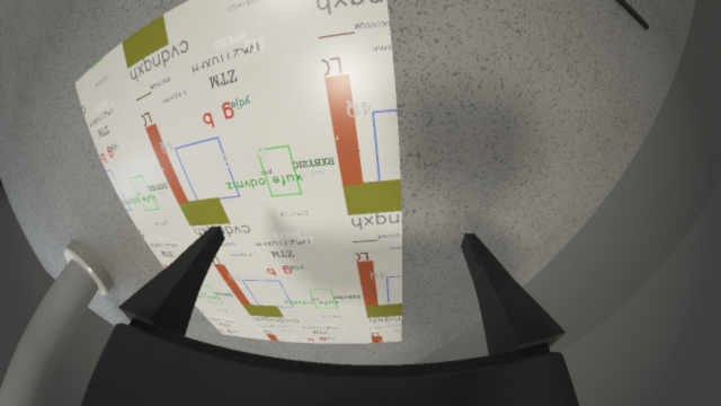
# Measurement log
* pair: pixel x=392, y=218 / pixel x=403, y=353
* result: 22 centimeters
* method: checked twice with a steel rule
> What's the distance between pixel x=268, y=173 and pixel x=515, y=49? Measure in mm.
I get 149 millimeters.
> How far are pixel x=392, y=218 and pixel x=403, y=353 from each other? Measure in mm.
220 millimeters, going by the figure you gave.
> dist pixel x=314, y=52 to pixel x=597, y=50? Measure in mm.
162 millimeters
